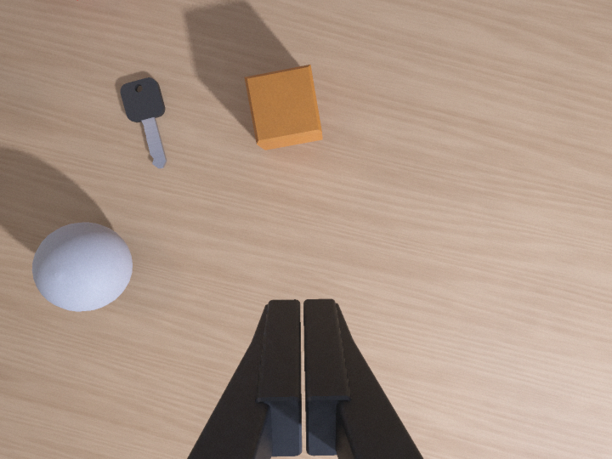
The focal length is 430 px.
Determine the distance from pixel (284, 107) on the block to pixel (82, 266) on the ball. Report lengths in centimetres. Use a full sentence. Measured in 3D, the distance from pixel (284, 107) on the block to pixel (82, 266) on the ball is 11 cm.
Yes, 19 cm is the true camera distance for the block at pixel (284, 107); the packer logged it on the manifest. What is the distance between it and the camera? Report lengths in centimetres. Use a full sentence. Measured from the camera, the block at pixel (284, 107) is 19 cm away.
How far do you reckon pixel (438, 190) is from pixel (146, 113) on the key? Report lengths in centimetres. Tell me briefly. Pixel (146, 113) on the key and pixel (438, 190) are 16 cm apart.
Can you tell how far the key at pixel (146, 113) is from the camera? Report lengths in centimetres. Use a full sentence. Relative to the camera, the key at pixel (146, 113) sits at a depth of 22 cm.
